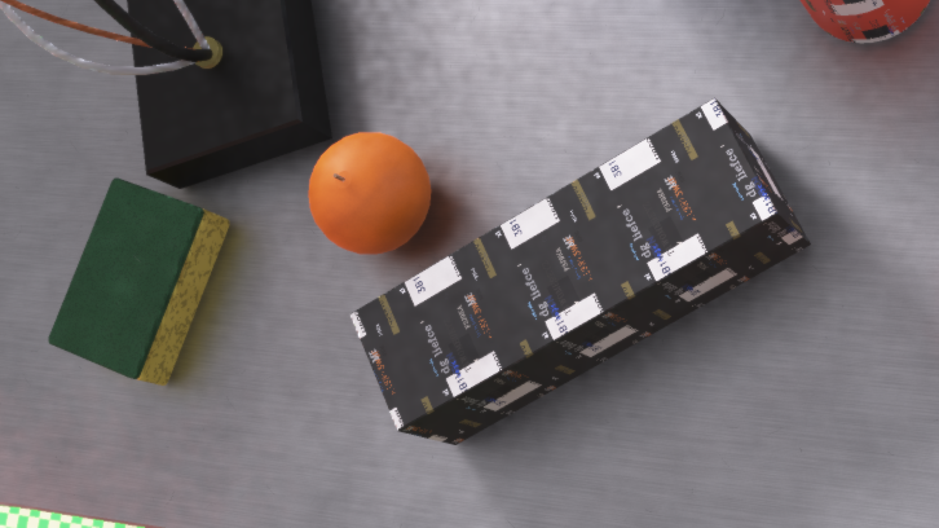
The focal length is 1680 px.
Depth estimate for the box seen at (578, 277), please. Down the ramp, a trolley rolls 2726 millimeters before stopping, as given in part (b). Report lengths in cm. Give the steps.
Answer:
Actual span ≈ 23.8 cm
Endpoints: (380, 386), (768, 168)
Apparent span = sqrt((768 - 380)^2 + (386 - 168)^2) = 445 px
Distance from the camera = focal length * actual span / apparent span = 1680 * 23.8 / 445 = 89.9 cm
